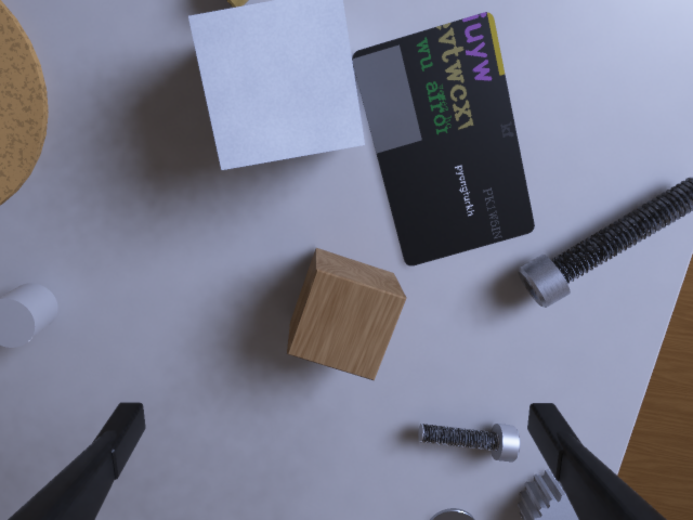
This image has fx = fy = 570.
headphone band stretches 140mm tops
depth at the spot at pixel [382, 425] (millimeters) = 250
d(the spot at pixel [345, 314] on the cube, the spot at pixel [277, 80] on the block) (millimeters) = 82
